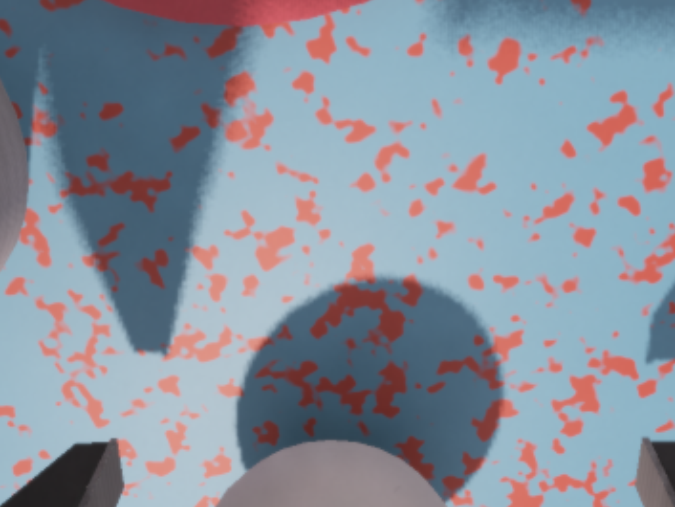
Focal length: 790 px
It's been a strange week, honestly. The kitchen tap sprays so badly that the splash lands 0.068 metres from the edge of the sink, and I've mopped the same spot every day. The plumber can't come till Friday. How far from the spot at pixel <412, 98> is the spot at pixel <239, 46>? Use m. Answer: About 0.024 metres
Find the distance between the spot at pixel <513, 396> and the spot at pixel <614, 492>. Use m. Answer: About 0.026 metres
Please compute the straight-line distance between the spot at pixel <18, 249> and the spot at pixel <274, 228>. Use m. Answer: About 0.038 metres
